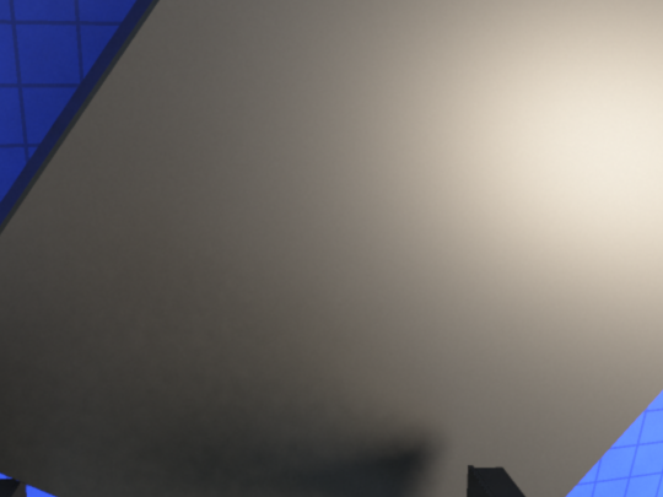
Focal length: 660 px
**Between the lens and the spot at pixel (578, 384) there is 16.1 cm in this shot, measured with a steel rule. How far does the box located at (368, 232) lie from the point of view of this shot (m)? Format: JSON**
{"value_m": 0.131}

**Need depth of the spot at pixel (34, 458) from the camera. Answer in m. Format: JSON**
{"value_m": 0.126}

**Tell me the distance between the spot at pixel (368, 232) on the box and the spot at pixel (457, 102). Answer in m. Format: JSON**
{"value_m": 0.03}

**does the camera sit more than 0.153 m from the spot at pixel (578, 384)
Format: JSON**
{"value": true}

